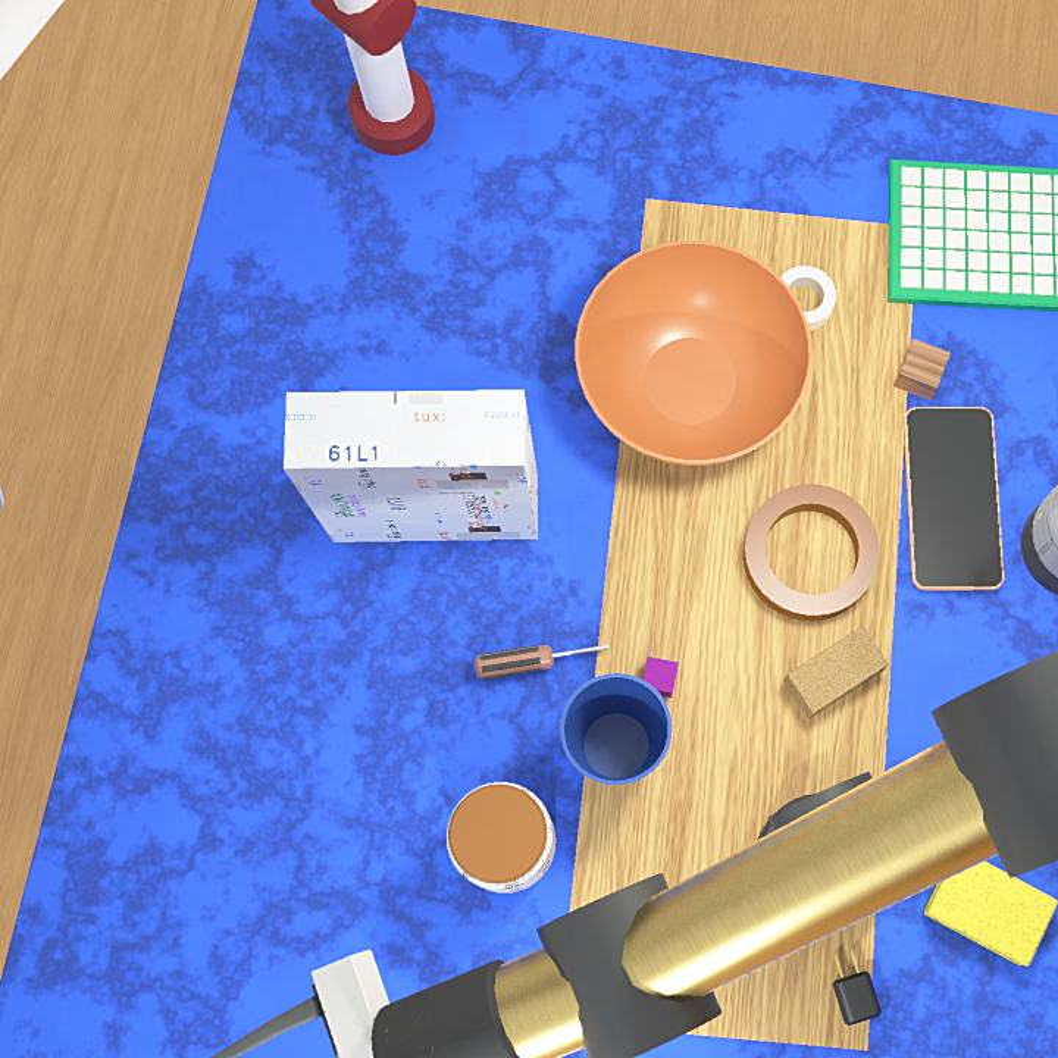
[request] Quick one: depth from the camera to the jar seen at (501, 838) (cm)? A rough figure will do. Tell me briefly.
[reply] Estimated at 117 cm.
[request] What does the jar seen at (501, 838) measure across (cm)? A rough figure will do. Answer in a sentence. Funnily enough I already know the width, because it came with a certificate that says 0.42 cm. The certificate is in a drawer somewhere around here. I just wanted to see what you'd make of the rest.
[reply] It looks closer to 8 cm, so I'd double-check that 0.42 cm.
